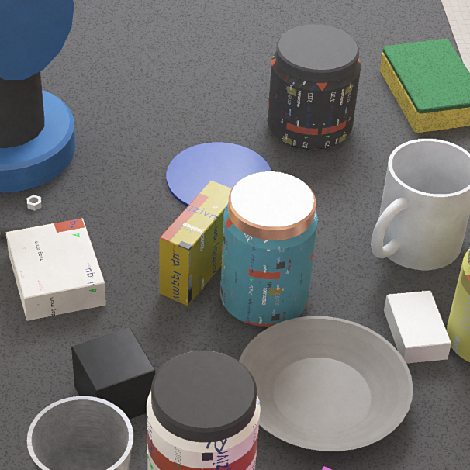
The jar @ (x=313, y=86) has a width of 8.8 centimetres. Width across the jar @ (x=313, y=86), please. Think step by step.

True size = 8.8 cm (as stated)
There's nothing to calculate: the width is 8.8 cm.
